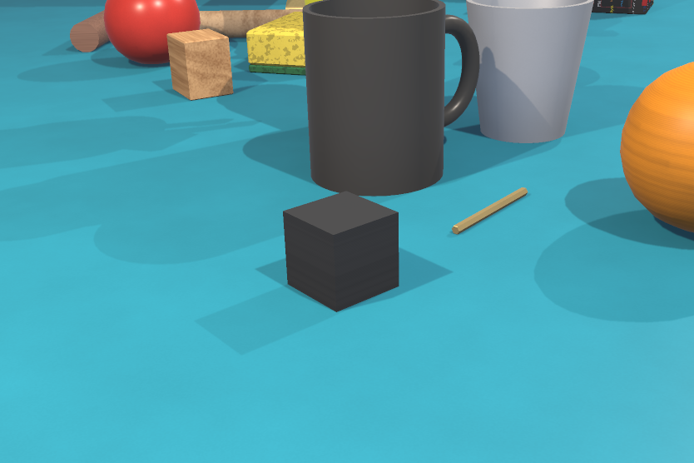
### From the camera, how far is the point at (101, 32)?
roughly 79 cm

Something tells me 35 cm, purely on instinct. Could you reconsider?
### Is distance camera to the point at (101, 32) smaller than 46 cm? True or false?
false

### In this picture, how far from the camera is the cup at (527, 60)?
roughly 48 cm

